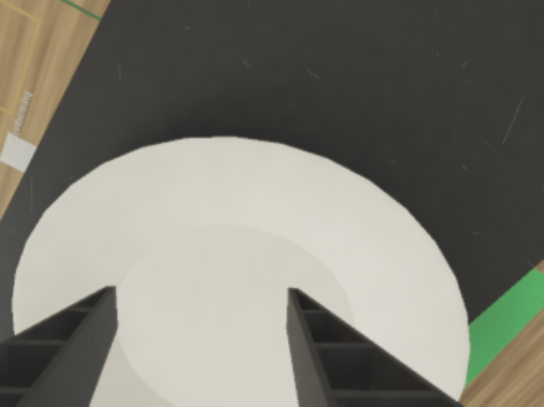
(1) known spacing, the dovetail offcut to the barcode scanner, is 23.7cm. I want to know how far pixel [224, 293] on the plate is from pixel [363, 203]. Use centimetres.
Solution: Around 8.7cm
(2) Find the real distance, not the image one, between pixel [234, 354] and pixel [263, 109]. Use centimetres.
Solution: Around 13.4cm
